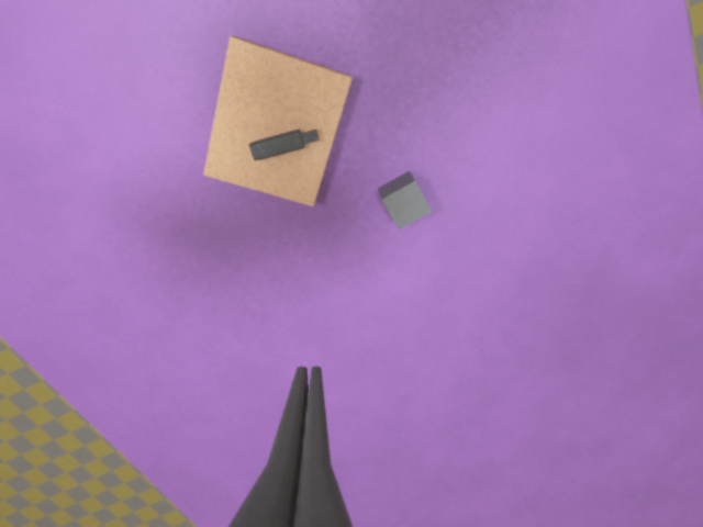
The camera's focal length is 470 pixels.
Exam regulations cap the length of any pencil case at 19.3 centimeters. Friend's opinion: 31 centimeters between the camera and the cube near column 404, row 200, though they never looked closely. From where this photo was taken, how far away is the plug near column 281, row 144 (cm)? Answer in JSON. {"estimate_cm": 35}
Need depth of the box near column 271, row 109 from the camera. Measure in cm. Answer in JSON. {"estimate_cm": 34.9}
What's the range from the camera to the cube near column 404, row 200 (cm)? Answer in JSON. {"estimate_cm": 37.5}
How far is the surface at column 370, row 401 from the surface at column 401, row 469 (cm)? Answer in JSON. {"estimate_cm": 11.2}
